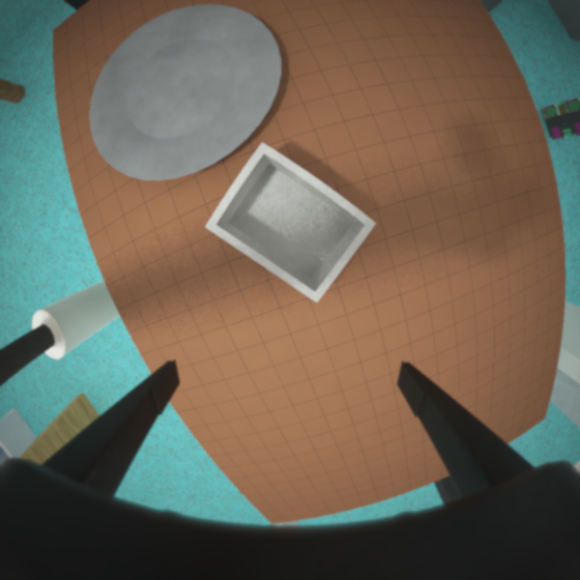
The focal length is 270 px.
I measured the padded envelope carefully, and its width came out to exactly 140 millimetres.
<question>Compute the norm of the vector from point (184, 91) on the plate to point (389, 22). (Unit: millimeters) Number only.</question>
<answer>288</answer>
